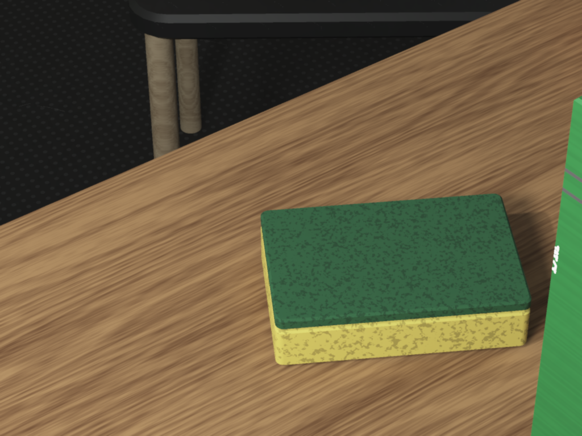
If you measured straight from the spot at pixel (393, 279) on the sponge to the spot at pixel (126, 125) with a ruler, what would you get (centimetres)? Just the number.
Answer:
159.7
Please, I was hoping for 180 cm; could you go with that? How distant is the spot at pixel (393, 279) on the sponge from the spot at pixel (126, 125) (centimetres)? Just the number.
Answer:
159.7
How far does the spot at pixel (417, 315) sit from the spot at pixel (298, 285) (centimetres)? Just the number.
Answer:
5.4
